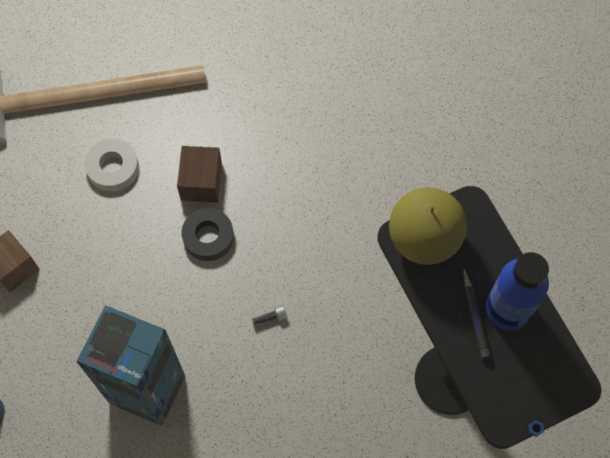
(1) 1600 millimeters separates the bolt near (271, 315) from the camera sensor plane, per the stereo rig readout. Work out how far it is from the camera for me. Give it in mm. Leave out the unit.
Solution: 1600
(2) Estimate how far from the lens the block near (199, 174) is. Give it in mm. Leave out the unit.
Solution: 1649
